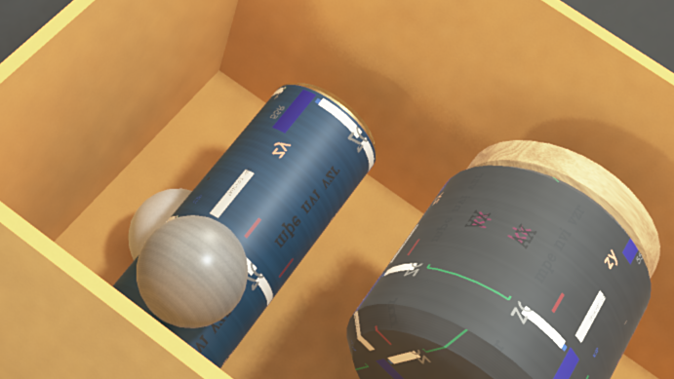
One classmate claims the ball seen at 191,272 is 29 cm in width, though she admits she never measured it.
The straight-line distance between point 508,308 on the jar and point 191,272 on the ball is 11 cm.
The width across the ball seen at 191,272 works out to 4 cm.
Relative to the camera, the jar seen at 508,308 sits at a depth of 35 cm.
